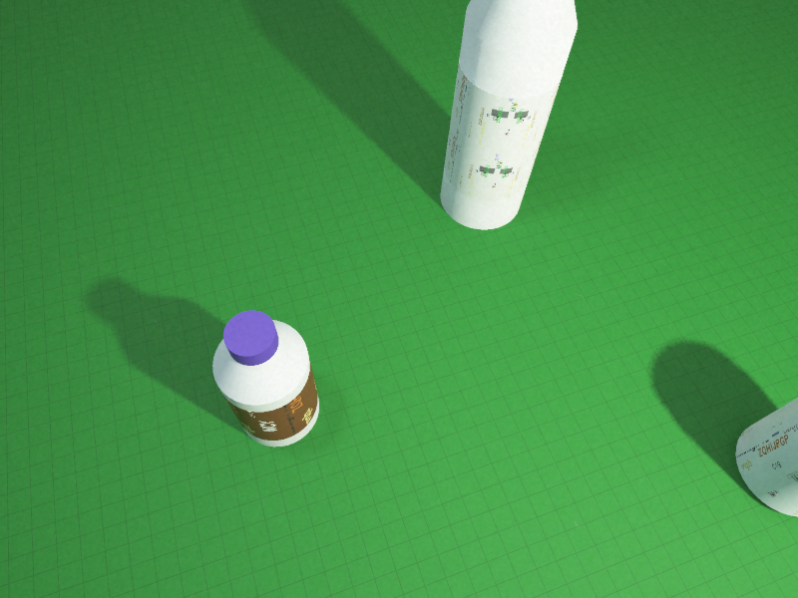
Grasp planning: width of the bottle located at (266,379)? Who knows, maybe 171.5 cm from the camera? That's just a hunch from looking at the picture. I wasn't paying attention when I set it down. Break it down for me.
Distance from the camera ≈ 36.5 cm
Opposite edges: (227, 401), (307, 353)
Apparent span = √((307 - 227)² + (401 - 353)²) = 93 px
Focal length ≈ 590 px
Actual span = distance from the camera × apparent span / focal length = 36.5 × 93 / 590 = 5.8 cm
